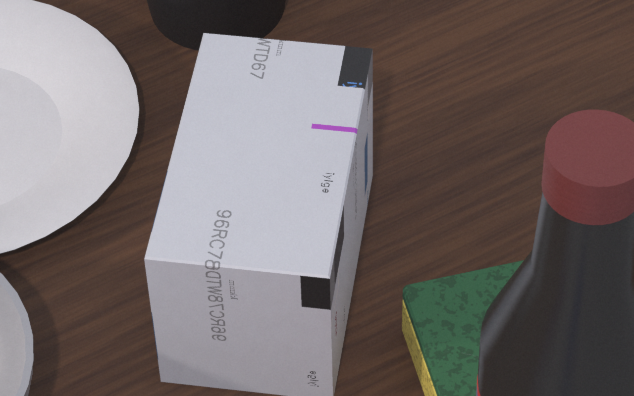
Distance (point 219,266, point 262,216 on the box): 1.1 in.
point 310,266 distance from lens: 29.8 in.
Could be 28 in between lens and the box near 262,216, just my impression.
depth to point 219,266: 29.9 in.
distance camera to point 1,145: 35.6 in.
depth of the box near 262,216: 30.5 in.
